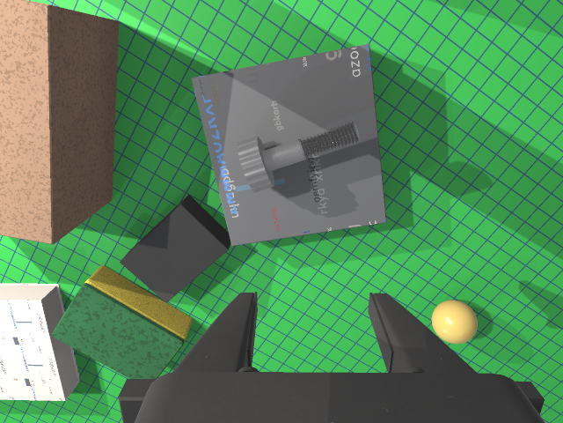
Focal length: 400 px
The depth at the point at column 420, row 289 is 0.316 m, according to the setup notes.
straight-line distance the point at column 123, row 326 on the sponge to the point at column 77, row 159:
0.131 m
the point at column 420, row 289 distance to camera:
0.316 m
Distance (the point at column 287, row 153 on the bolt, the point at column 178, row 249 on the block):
0.111 m
